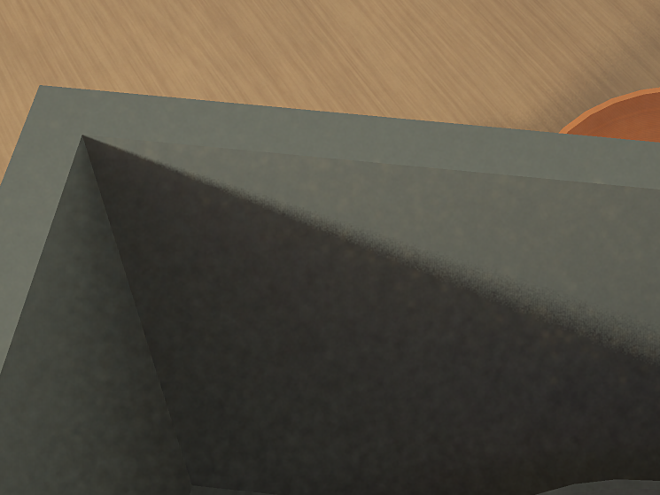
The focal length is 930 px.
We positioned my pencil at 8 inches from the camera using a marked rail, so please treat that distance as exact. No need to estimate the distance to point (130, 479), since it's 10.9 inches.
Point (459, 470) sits 13.3 inches from the camera.
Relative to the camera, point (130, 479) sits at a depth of 10.9 inches.
